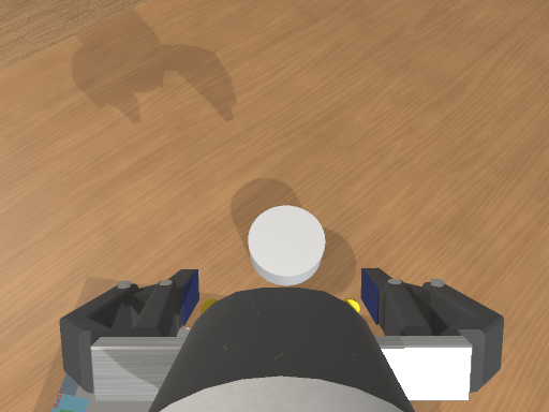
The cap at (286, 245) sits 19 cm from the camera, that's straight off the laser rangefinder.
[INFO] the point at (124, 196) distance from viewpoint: 22.2 cm
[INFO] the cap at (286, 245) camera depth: 19 cm
